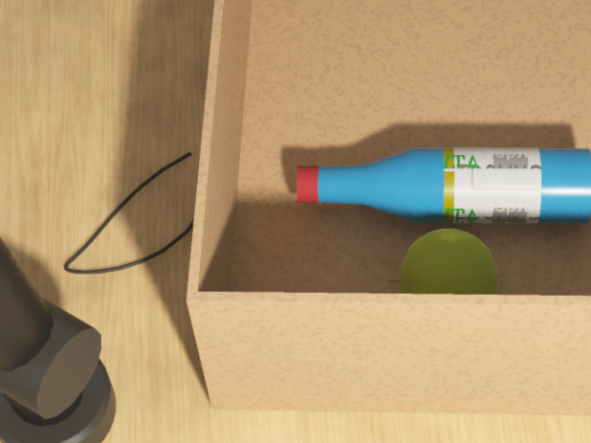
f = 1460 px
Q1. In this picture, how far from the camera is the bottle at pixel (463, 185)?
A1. about 1.132 m

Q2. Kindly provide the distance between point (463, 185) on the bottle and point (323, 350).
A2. about 0.2 m

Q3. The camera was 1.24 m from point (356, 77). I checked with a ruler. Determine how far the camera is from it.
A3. 1.24 m

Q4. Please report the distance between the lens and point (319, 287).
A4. about 1.132 m

